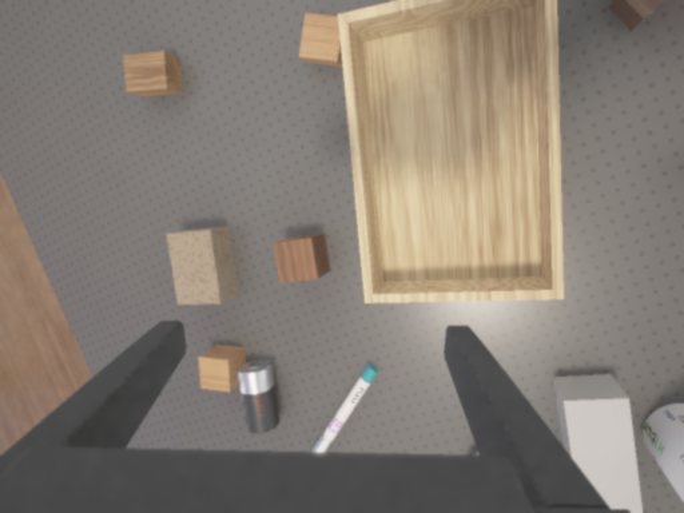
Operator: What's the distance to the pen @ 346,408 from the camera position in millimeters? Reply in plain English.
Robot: Roughly 394 mm from the viewpoint.
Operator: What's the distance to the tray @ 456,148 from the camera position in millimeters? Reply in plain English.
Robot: Estimated at 335 mm.
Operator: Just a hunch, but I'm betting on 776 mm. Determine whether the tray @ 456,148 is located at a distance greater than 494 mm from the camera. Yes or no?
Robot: No.
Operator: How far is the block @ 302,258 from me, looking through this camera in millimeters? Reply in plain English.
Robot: The depth is 355 mm.
